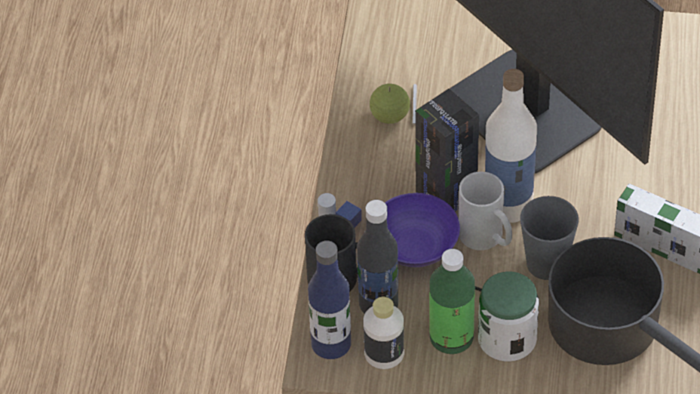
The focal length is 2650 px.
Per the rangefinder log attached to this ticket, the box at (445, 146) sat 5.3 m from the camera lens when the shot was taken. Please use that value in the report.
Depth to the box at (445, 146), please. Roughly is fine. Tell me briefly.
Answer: According to the information above, 5.3 m.
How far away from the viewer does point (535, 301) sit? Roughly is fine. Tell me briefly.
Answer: 5.2 m from the camera.
